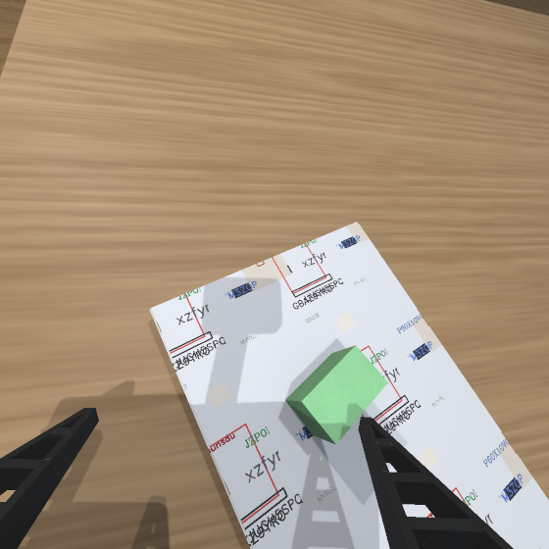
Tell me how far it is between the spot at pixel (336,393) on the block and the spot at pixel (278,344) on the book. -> 43mm
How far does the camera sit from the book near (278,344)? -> 157mm
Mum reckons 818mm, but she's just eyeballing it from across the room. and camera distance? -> 157mm
